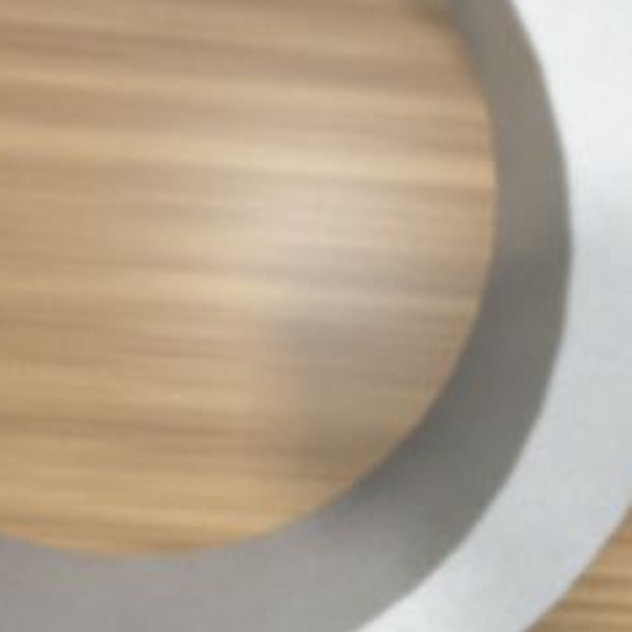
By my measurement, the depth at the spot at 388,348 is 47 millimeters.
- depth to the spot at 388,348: 47 millimeters
